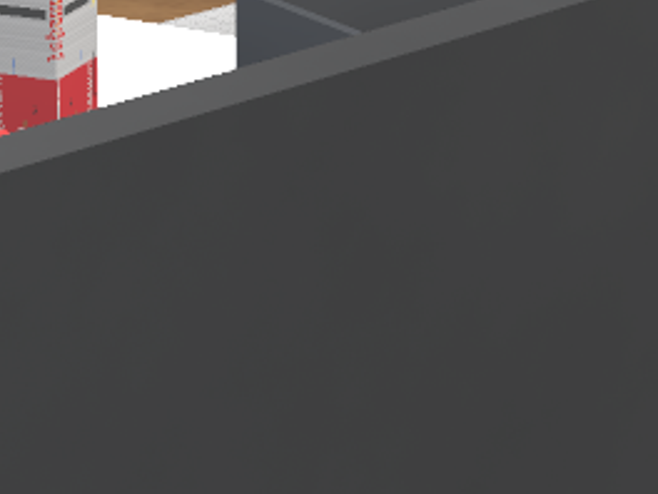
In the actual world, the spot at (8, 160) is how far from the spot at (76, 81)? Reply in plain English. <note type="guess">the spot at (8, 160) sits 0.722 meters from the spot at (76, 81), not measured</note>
Going straight from the spot at (8, 160) to the spot at (76, 81) covers 0.749 meters.
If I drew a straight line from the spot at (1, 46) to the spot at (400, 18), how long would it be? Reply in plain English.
A string stretched from the spot at (1, 46) to the spot at (400, 18) would measure 0.333 meters.
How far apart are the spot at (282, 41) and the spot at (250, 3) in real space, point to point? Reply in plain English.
Straight-line distance, the spot at (282, 41) to the spot at (250, 3): 0.032 meters.
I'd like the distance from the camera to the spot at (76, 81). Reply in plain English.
The scene depth at the spot at (76, 81) is 1.441 meters.
